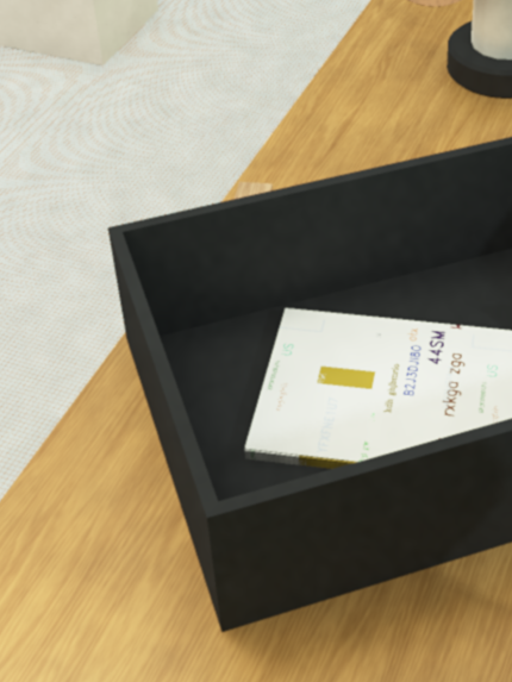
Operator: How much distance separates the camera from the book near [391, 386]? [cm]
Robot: 99 cm
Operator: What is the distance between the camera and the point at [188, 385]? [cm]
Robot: 102 cm
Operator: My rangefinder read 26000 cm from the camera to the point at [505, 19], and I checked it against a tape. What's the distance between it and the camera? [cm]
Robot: It looks closer to 126 cm, so I'd double-check that 26000 cm.
